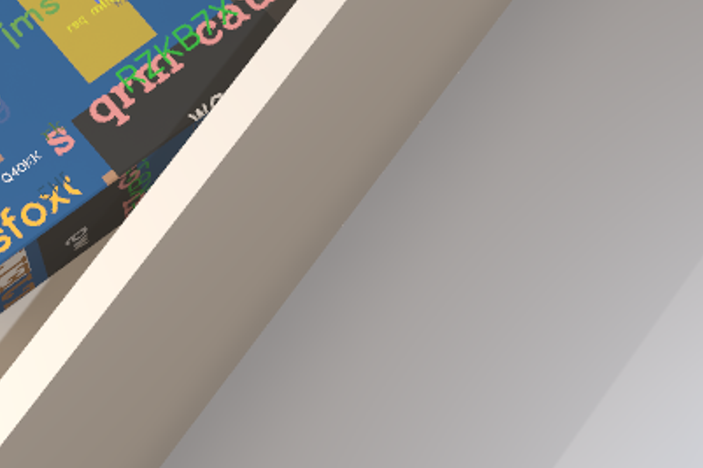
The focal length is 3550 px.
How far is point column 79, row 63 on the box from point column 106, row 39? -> 13 mm.
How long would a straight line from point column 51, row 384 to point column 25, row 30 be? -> 219 mm.
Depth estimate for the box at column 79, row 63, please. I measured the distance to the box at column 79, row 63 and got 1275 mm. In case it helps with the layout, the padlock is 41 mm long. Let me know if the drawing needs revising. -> 1275 mm.
